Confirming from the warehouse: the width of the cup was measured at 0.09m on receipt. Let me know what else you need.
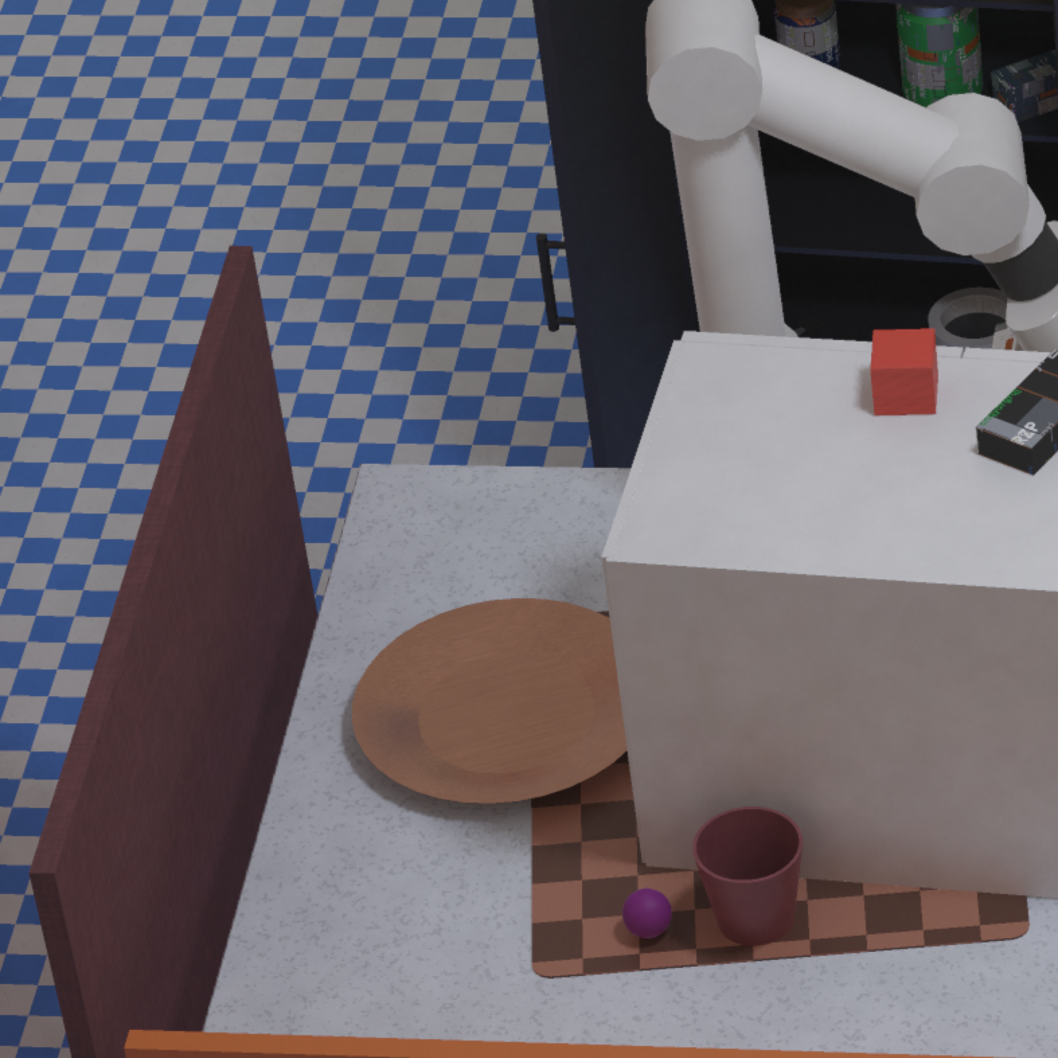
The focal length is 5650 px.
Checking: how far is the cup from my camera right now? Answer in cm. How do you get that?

Real size ≈ 9.0 cm, as given
Endpoints: (702, 876), (797, 876)
Size in pixels = 797 - 702 = 95 px
Depth = focal length · real size / size in pixels = 5650 · 9.0 / 95 = 535.3 cm
